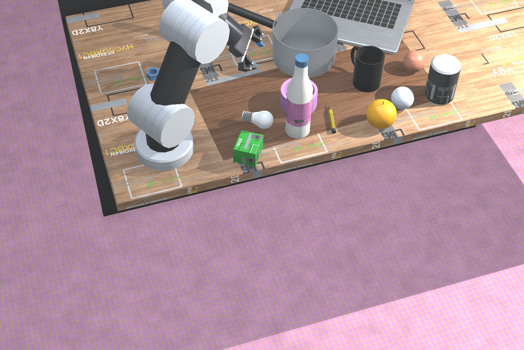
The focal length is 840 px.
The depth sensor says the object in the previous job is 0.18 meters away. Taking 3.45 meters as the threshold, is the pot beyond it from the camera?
No.
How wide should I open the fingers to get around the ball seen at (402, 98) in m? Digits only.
0.05
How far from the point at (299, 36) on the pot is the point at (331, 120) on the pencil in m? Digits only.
0.33
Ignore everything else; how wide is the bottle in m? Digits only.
0.06
